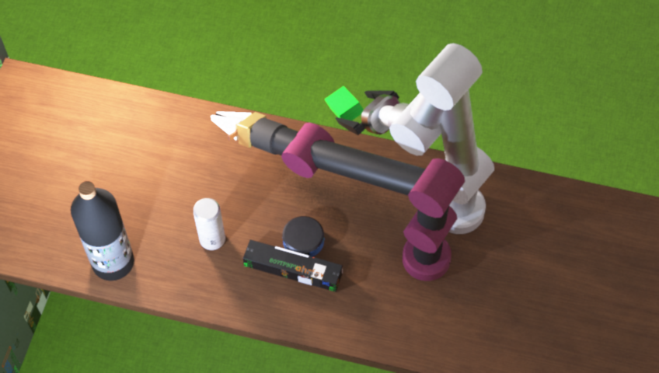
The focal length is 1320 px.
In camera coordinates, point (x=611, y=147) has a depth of 3.8 meters.
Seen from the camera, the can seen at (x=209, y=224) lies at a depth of 2.6 meters.
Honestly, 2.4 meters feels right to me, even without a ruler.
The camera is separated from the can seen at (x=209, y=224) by 2.6 meters.
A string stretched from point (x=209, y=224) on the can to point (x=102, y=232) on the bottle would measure 0.2 meters.
